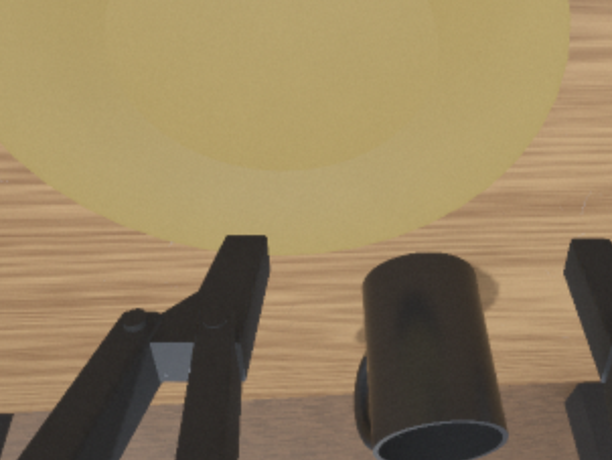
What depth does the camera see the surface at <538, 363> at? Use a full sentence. In camera coordinates, the surface at <538, 363> has a depth of 0.502m.
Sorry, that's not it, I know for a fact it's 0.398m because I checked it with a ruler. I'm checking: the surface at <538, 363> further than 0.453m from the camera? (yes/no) no
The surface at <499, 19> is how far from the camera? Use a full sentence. The z-distance from the camera to the surface at <499, 19> is 0.176m.
